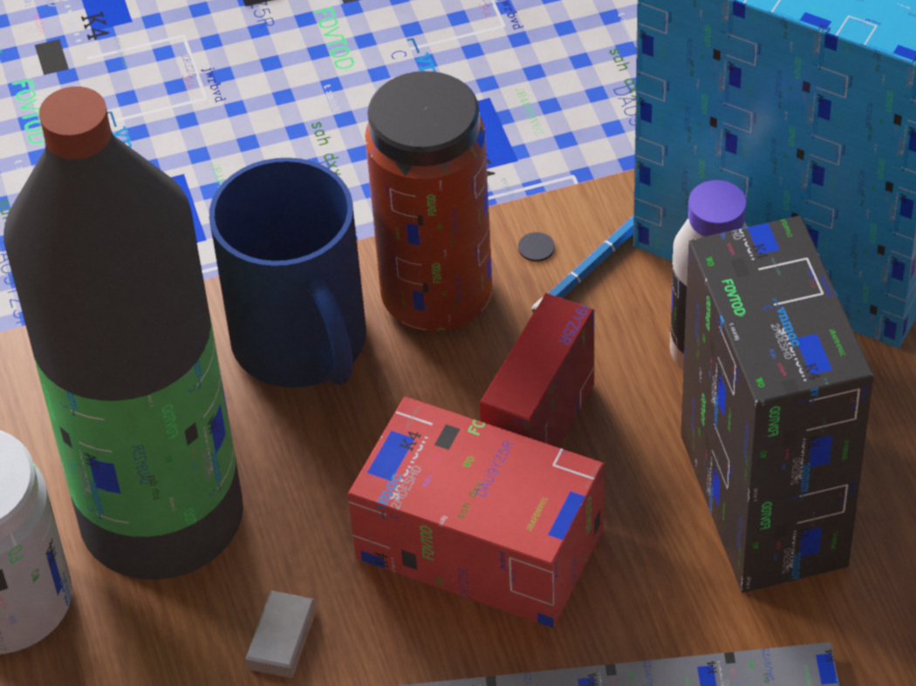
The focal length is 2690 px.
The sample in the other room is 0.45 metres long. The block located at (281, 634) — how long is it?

0.04 metres

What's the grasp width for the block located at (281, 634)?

0.03 metres

